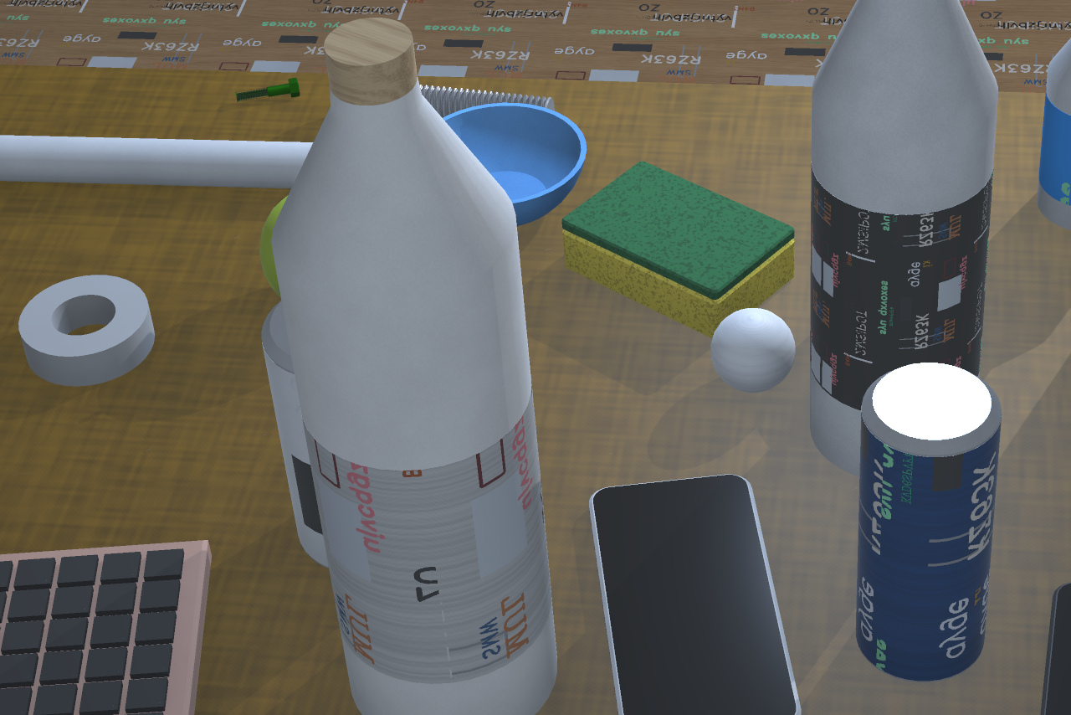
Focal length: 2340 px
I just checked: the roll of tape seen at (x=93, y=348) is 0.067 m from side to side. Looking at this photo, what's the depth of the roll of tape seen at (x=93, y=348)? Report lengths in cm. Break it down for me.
Real size ≈ 6.7 cm, as given
Opposite edges: (23, 347), (150, 313)
Apparent size = sqrt((150 - 23)^2 + (347 - 313)^2) = 131 px
Depth = focal length * real size / apparent size = 2340 * 6.7 / 131 = 119.7 cm
